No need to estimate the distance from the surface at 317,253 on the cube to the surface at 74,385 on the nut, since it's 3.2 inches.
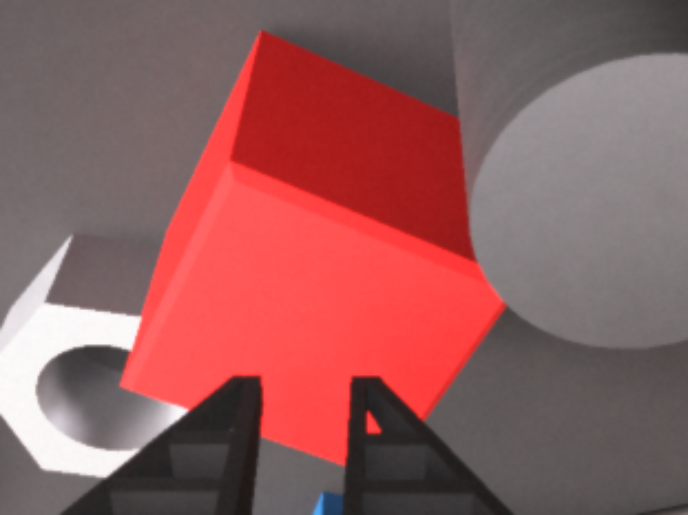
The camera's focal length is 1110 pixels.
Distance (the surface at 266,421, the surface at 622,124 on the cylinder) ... 2.9 inches.
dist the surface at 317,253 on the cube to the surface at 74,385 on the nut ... 3.2 inches.
